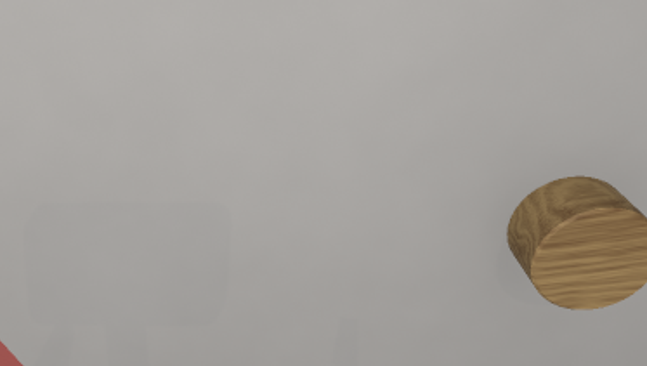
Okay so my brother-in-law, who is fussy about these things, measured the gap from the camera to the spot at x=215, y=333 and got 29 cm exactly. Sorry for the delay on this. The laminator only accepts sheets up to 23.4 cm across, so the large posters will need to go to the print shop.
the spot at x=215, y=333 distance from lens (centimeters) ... 29
